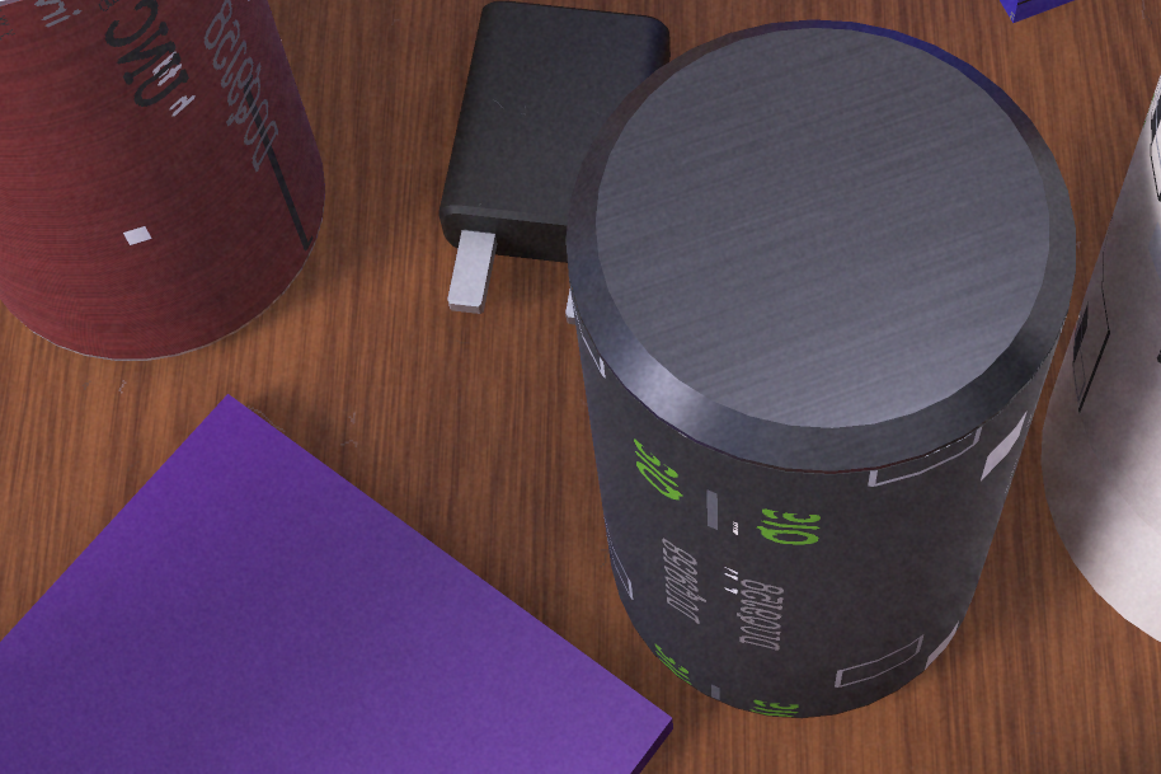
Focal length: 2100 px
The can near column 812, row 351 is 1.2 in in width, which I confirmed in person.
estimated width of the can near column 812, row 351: 1.2 in
